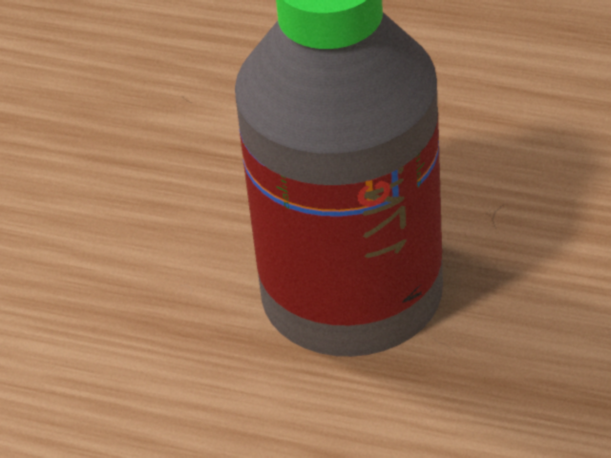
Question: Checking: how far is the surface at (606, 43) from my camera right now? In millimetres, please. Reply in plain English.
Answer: The surface at (606, 43) is at a depth of 711 mm.

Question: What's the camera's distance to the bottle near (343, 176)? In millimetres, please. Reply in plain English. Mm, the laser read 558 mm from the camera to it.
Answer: The bottle near (343, 176) is at a depth of 558 mm.

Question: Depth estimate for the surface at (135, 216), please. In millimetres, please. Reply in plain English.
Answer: The z-distance from the camera to the surface at (135, 216) is 666 mm.

